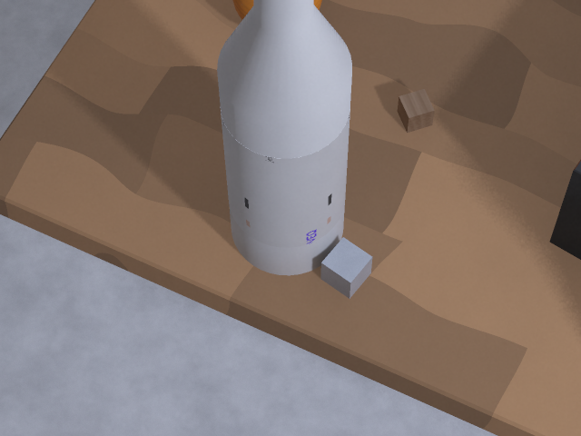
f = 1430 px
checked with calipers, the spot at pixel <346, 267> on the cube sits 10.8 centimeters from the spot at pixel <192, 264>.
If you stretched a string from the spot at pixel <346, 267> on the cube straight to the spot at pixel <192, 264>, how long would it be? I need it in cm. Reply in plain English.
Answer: 10.8 centimeters, as you mentioned.
